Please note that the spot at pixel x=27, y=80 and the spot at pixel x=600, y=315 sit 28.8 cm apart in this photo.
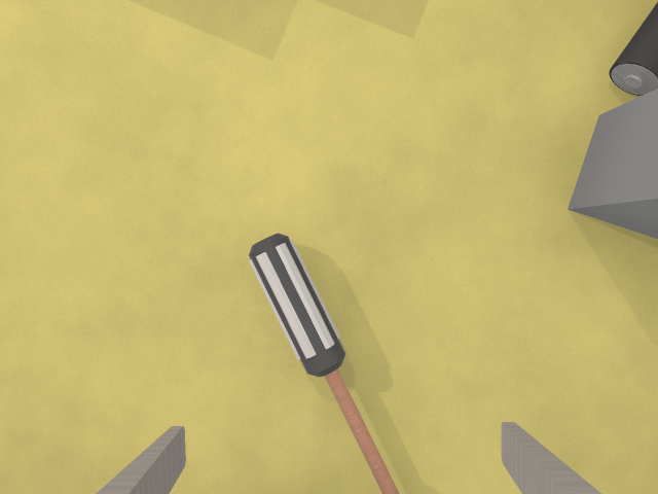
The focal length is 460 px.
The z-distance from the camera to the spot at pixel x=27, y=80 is 21.1 cm.
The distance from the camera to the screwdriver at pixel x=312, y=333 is 19.4 cm.
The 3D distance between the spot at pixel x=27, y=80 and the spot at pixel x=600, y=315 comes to 28.8 cm.
